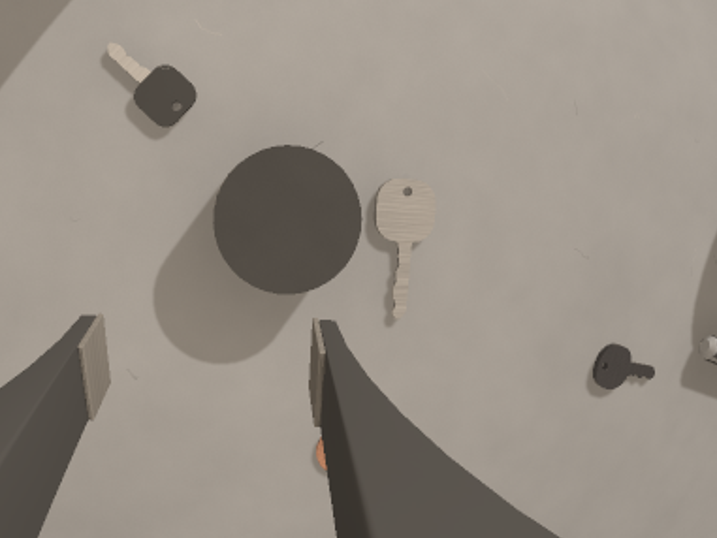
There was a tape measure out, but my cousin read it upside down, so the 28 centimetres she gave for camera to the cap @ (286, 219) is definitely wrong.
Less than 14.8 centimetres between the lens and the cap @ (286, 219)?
nope
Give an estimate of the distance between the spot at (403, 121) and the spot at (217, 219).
~8.9 centimetres
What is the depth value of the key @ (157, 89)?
~20.2 centimetres
